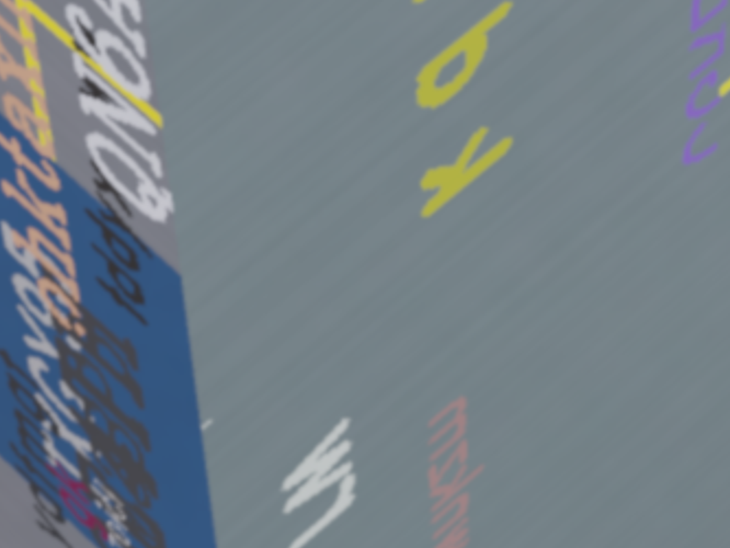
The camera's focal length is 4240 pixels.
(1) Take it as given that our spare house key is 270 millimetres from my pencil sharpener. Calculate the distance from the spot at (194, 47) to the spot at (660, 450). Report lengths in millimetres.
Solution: About 116 millimetres
